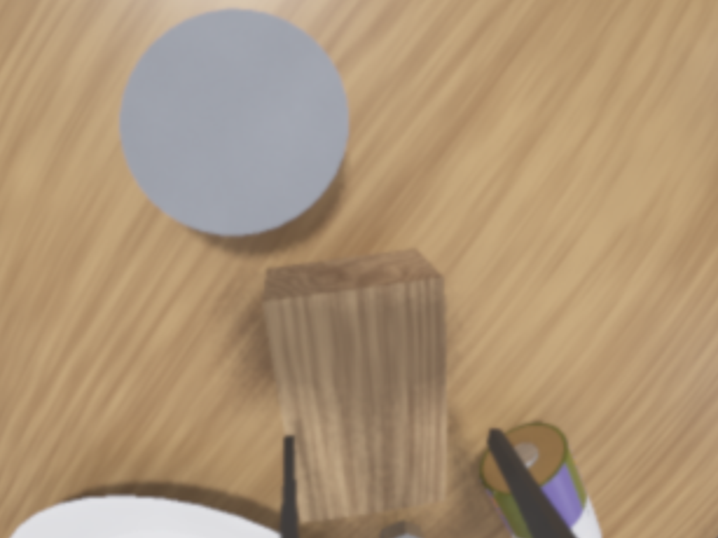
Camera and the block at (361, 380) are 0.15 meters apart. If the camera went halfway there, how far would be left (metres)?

0.075

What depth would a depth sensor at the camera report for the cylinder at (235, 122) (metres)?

0.124

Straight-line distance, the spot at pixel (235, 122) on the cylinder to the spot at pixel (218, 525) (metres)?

0.146

